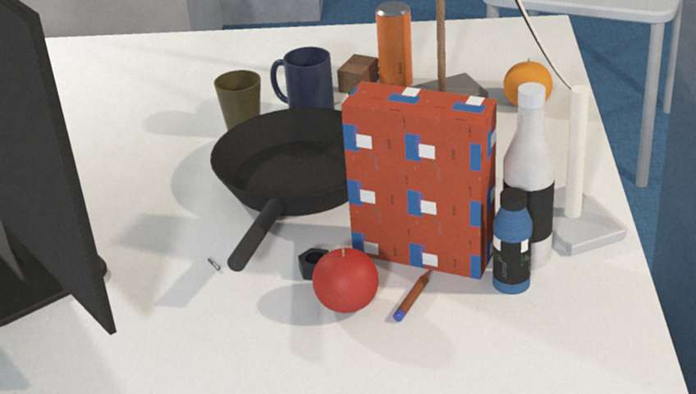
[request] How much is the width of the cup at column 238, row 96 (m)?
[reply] 0.06
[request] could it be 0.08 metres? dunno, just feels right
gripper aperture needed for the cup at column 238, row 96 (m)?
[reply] 0.06
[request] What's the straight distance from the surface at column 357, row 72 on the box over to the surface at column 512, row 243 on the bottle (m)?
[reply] 0.54
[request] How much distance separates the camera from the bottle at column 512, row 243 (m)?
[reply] 1.21
